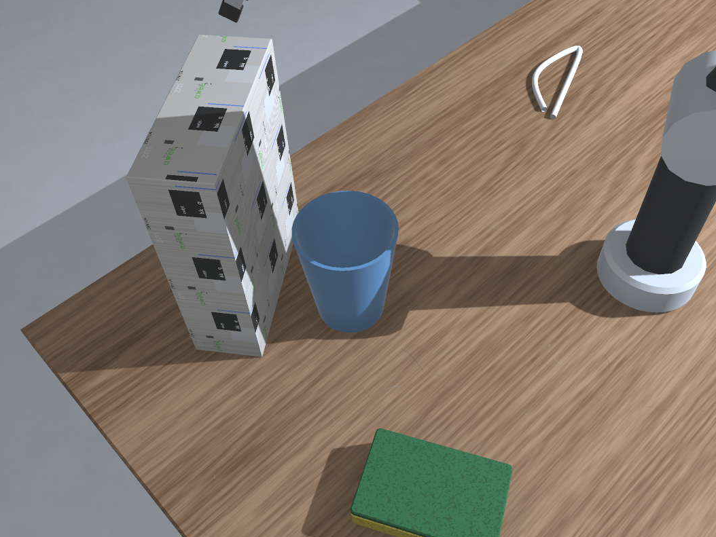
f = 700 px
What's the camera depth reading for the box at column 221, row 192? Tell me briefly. Looks like 457 millimeters.
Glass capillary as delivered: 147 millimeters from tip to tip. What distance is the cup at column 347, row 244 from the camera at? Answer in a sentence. The camera is 619 millimeters from the cup at column 347, row 244.
